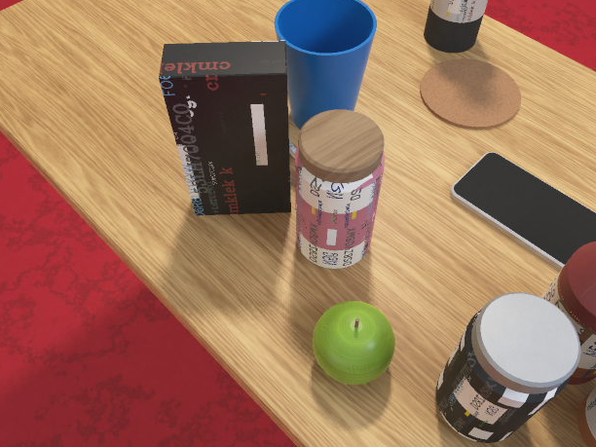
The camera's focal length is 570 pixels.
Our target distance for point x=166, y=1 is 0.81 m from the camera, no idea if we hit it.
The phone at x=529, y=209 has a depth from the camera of 0.504 m.
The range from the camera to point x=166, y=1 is 0.7 m.
